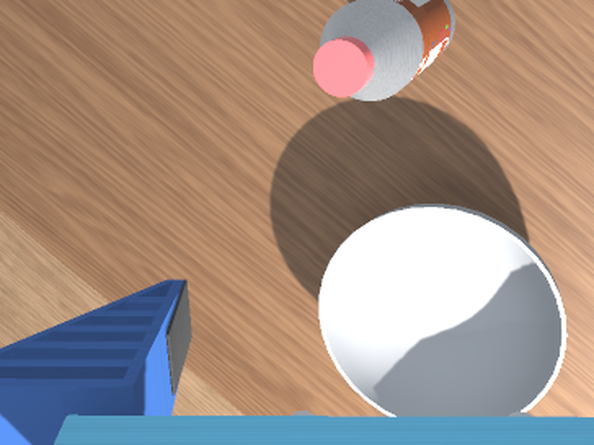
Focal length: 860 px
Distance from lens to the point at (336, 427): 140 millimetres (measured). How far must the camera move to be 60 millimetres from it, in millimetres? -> 80 millimetres
